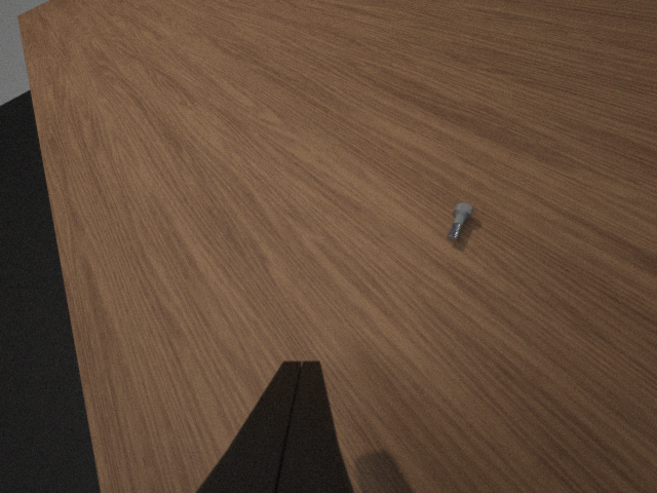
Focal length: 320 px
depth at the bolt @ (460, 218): 0.188 m
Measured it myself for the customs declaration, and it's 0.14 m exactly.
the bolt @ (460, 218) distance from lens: 0.14 m
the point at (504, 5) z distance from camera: 0.244 m
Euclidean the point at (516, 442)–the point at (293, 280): 0.101 m
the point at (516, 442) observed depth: 0.098 m
